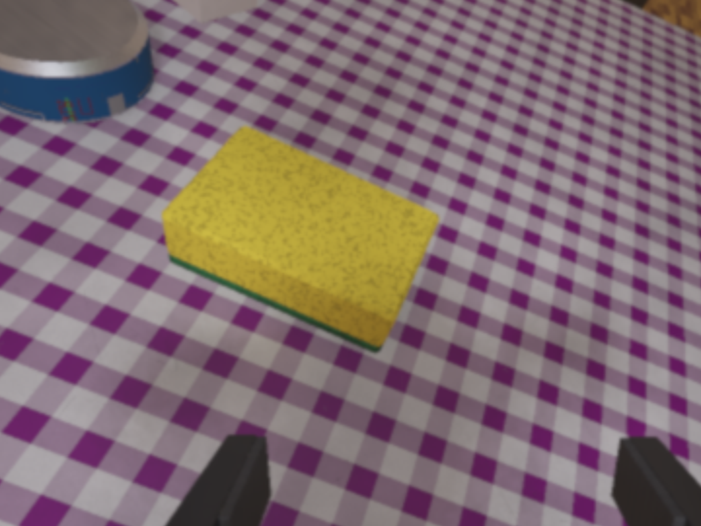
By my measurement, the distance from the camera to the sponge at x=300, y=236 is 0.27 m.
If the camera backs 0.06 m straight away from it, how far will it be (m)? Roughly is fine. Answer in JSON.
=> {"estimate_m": 0.33}
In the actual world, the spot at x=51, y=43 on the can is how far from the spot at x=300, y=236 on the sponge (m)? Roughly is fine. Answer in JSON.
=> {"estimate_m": 0.18}
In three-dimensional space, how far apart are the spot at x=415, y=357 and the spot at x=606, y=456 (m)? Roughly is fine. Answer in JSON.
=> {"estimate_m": 0.12}
